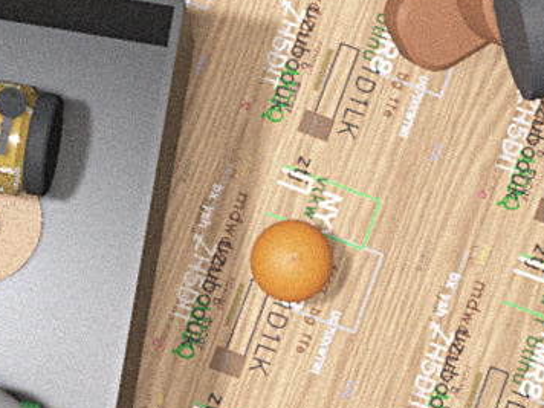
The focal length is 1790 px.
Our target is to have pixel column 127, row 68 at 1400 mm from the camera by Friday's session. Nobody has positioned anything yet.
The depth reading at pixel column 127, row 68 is 1323 mm.
